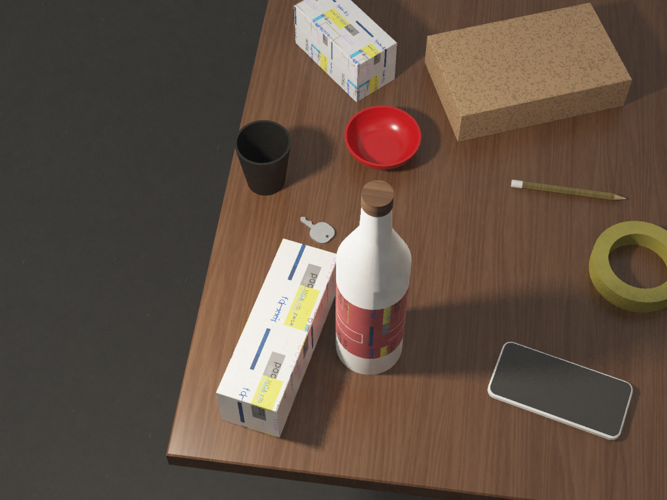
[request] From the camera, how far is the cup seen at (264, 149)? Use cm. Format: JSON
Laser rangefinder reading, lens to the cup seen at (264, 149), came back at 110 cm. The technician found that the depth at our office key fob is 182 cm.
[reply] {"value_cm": 110}
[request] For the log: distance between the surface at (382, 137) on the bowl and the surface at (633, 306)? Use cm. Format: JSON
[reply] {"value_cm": 30}
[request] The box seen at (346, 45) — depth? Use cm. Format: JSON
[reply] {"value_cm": 113}
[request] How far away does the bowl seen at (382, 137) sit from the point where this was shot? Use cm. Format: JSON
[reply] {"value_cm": 114}
